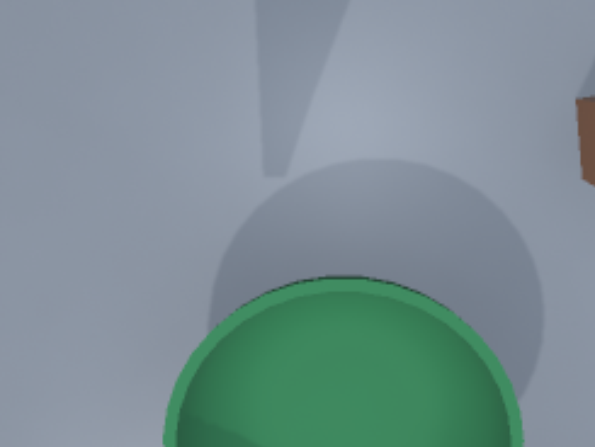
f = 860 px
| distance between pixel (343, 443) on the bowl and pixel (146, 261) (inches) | 2.8 |
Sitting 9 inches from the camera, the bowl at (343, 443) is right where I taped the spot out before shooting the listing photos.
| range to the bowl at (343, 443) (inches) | 9 |
